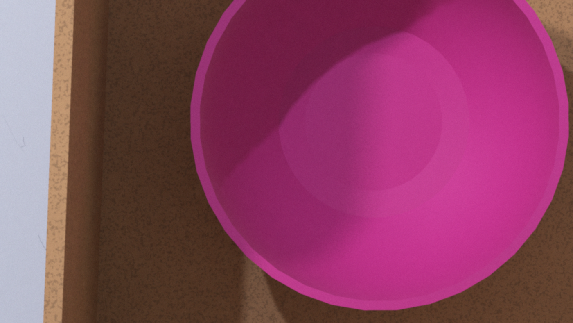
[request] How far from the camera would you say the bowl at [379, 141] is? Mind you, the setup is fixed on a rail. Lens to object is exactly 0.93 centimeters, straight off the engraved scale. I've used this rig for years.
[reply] That 0.93 centimeters doesn't fit this picture. I'd estimate 73 centimeters.
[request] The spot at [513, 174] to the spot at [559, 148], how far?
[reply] About 3 centimeters, straight-line.
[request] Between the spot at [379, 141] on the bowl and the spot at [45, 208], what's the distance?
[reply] Roughly 12 centimeters in a straight line.
